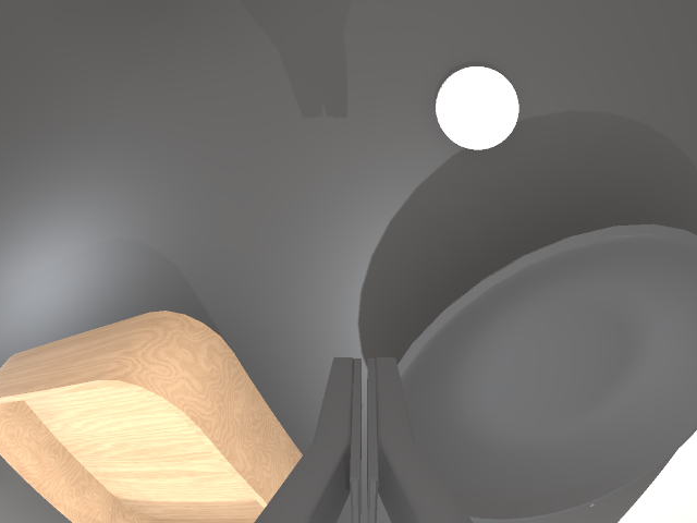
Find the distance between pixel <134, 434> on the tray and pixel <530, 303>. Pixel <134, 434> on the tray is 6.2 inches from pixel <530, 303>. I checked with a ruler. 6.2 inches
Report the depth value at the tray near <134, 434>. around 5.8 inches
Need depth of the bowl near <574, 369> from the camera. around 4.6 inches
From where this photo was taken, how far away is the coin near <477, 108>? around 3.4 inches
